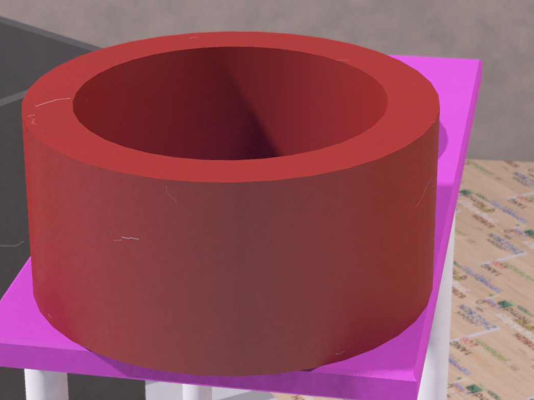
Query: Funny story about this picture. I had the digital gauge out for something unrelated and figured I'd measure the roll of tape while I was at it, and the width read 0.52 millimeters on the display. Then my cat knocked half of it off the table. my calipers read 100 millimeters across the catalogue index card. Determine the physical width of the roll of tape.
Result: That 0.52 millimeters doesn't fit this picture. I'd estimate 97 millimeters.
